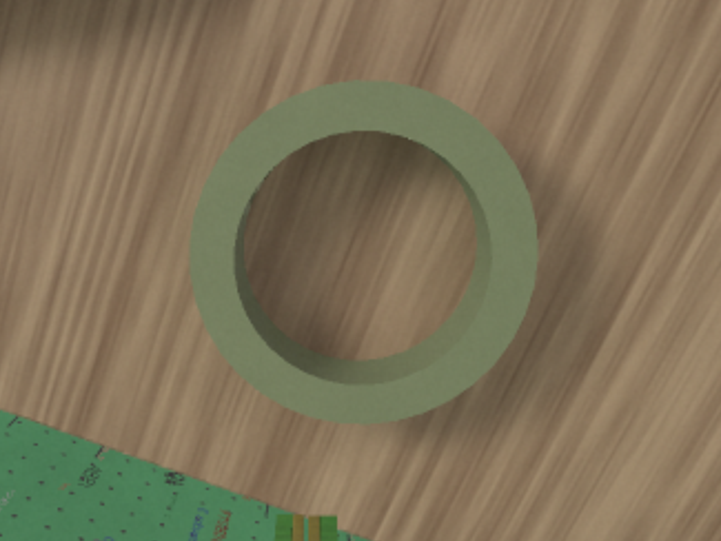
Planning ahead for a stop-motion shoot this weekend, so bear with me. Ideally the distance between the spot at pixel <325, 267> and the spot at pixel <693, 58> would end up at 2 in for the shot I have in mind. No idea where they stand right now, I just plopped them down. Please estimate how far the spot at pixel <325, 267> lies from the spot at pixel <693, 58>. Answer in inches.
It's about 5 in.
